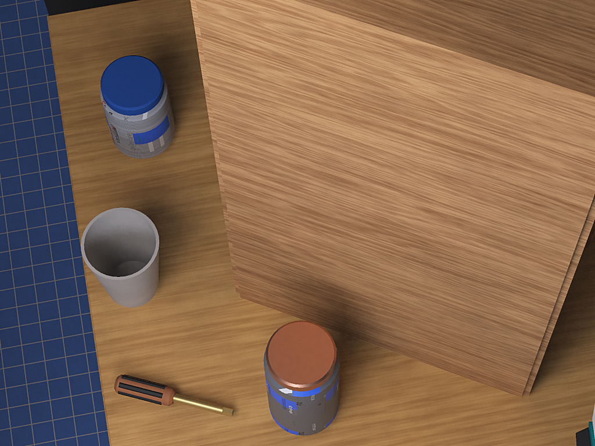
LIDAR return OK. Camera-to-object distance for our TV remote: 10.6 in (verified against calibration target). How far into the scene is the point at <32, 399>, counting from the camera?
88.1 in
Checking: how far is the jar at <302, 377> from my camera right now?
54.1 in
